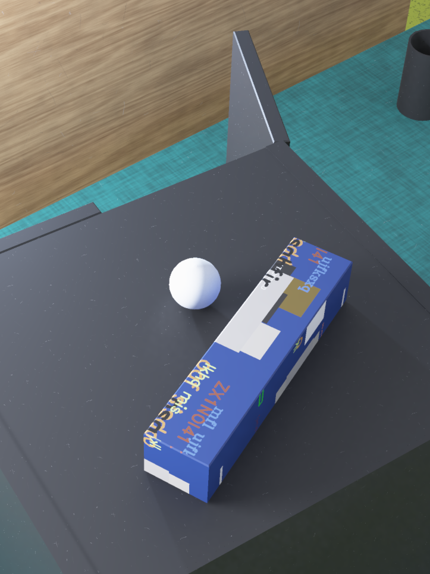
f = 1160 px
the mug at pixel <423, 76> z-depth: 1652 mm
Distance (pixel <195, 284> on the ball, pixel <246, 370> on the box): 87 mm
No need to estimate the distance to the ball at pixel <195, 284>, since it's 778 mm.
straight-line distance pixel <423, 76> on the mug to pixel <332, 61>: 270 mm
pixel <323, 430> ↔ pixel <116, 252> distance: 208 mm
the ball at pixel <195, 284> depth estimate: 778 mm
